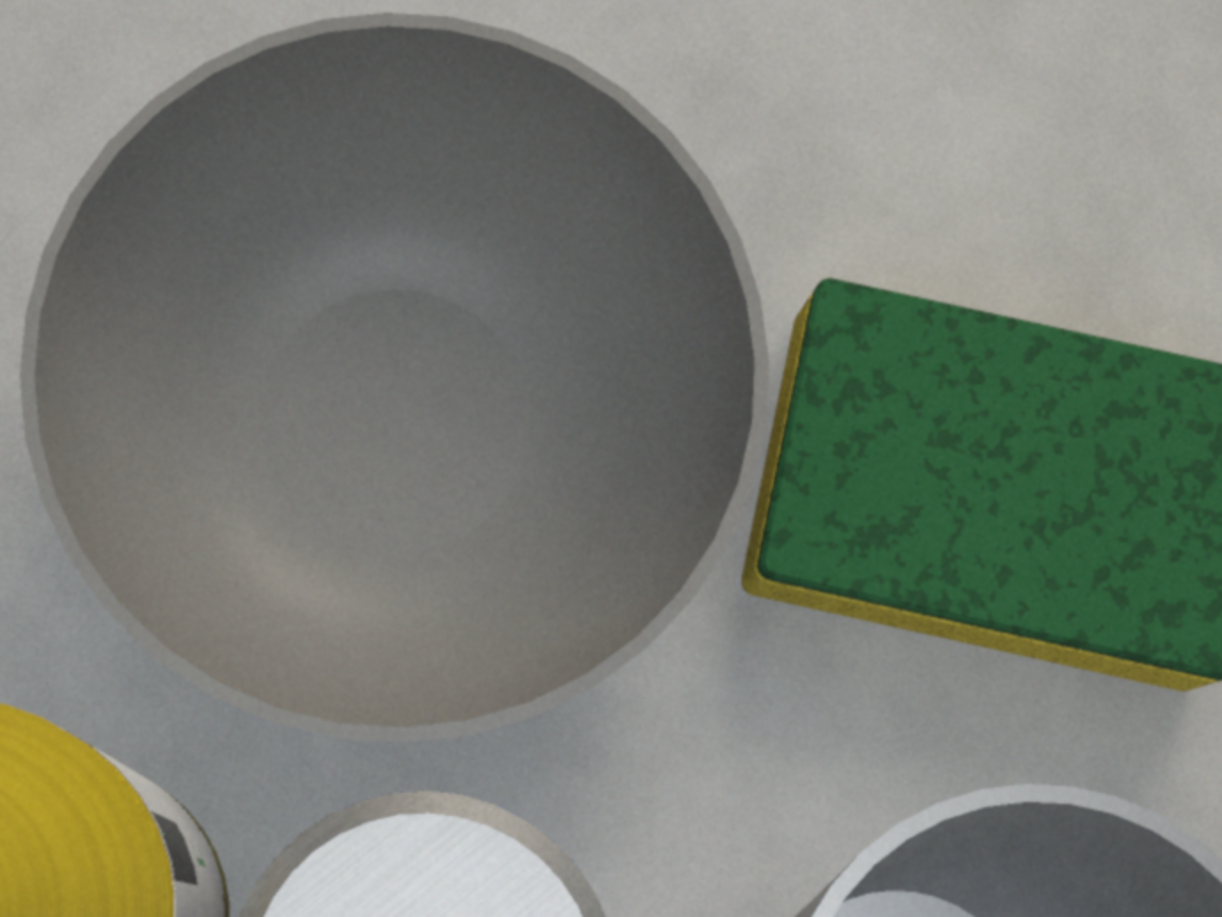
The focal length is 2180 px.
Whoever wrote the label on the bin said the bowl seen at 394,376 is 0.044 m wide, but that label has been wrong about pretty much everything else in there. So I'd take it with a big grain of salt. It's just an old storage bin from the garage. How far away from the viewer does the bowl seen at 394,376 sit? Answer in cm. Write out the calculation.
Real size: about 15.3 cm
Opposite edges: (87, 172), (702, 582)
Size in the image = sqrt((702 - 87)^2 + (582 - 172)^2) = 739 px
Depth = focal length * real size / size in the image = 2180 * 15.3 / 739 = 45.1 cm
